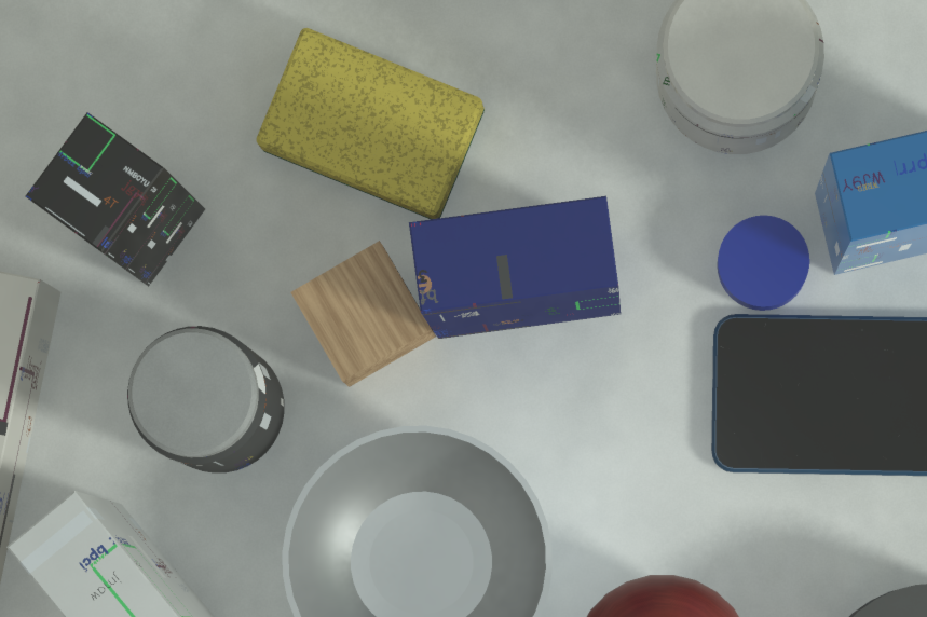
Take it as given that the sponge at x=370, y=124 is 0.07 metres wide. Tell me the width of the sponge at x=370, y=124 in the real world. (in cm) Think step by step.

True span = 7.0 cm (your figure)
Answer: 7.0 cm
